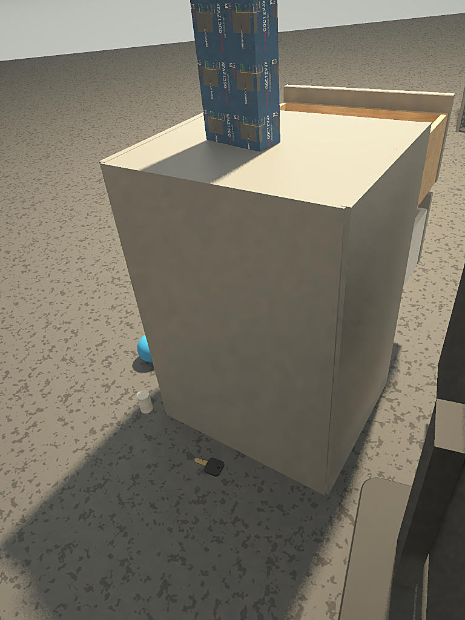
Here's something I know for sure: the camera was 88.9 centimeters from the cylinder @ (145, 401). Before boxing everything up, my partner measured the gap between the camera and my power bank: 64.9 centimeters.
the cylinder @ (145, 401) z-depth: 88.9 centimeters
